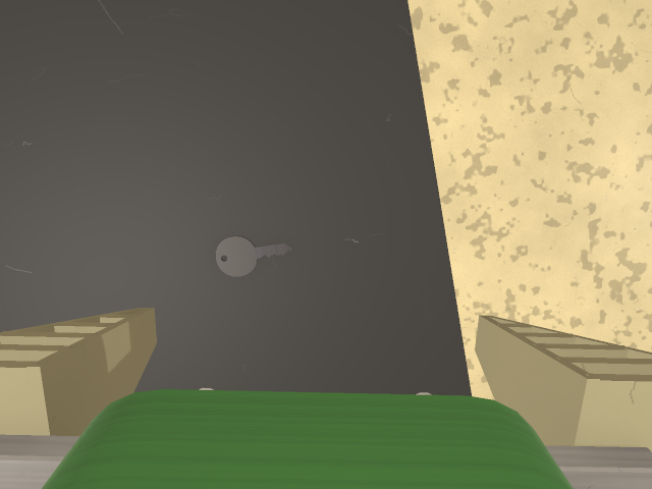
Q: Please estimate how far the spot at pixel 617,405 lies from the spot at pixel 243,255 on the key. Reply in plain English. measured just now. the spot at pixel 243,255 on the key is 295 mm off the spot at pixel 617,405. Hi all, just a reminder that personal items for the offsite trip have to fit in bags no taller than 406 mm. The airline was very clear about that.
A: That's given as 295 mm.
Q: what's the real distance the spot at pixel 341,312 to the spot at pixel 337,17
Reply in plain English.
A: It comes to 218 mm.
